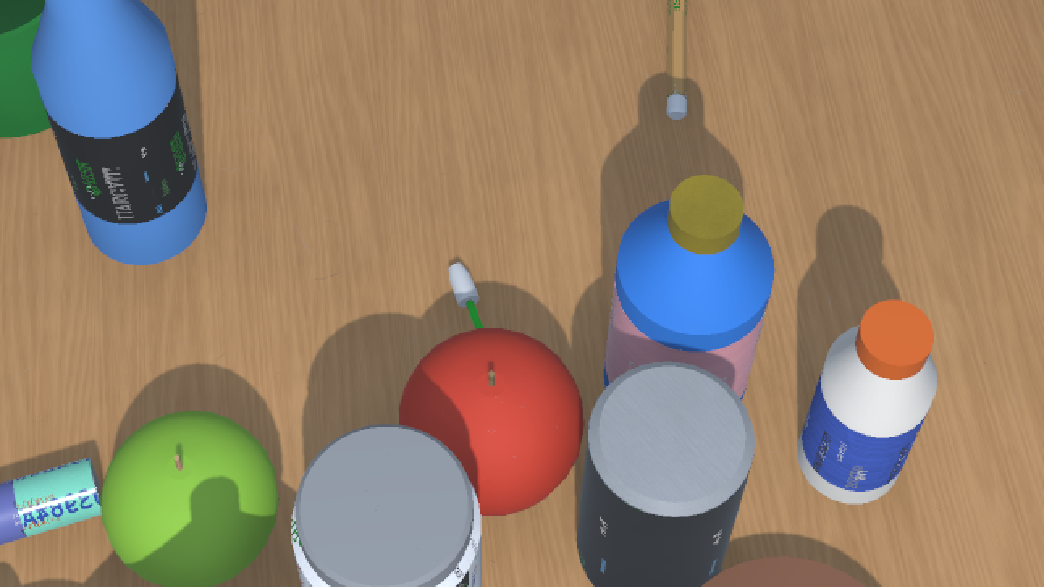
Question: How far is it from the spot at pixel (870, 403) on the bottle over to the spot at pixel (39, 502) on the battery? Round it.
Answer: Going straight from the spot at pixel (870, 403) on the bottle to the spot at pixel (39, 502) on the battery covers 36cm.

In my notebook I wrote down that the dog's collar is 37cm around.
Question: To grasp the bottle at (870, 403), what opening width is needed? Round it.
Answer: The span of the bottle at (870, 403) from edge to edge is 5cm.

